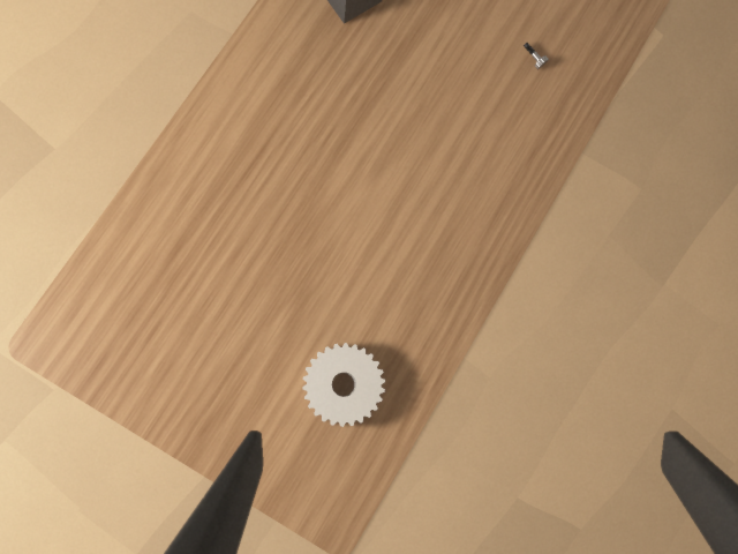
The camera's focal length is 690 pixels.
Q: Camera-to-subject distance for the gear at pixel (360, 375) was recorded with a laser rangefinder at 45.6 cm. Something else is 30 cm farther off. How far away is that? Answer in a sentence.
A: That comes to 75.6 cm.
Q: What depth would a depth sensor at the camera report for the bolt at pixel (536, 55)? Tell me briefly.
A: 51.5 cm.
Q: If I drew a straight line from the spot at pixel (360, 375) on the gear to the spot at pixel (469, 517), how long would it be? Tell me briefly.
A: 12.2 cm
